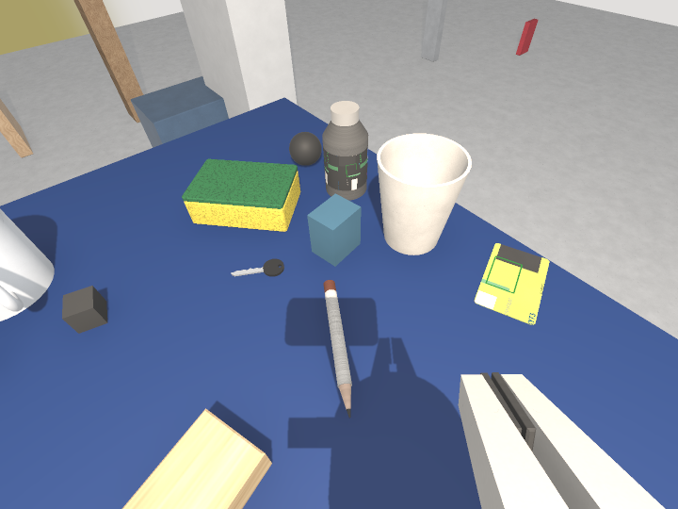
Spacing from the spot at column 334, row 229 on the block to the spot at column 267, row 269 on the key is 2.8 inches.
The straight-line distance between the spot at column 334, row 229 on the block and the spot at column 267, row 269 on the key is 2.8 inches.
